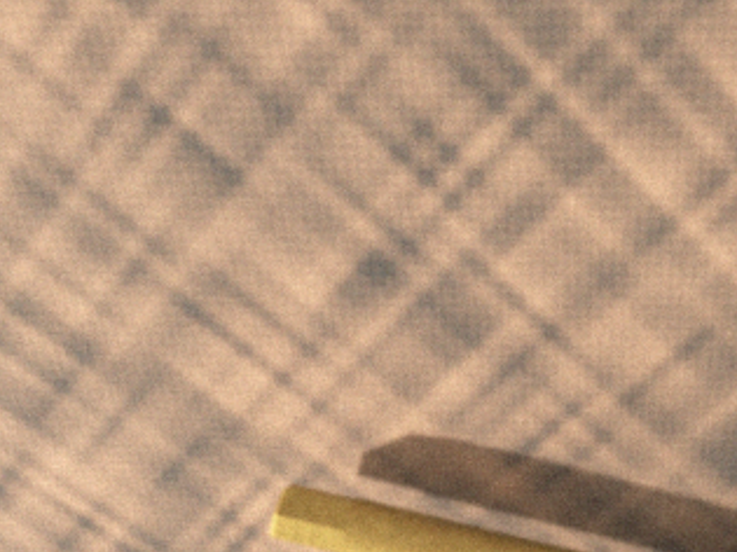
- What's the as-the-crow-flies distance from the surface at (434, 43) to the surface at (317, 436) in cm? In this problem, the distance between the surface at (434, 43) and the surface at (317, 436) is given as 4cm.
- 4cm
